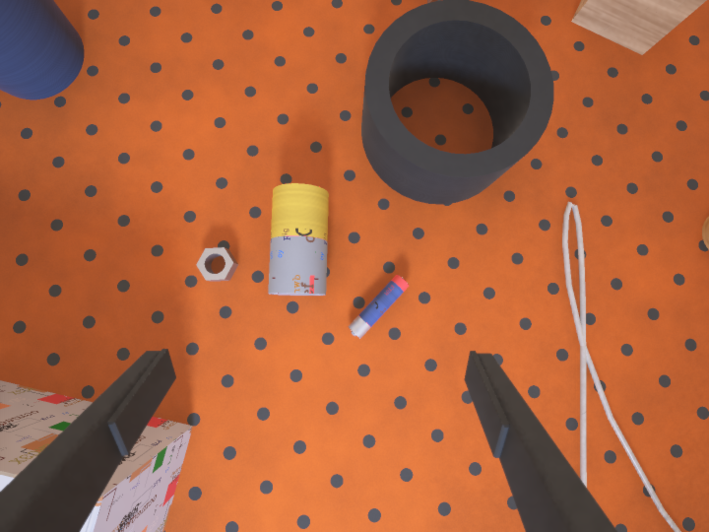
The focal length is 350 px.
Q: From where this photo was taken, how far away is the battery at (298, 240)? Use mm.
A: 189
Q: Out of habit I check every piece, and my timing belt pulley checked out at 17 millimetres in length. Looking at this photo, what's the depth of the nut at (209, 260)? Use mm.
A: 215
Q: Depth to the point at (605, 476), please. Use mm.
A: 210
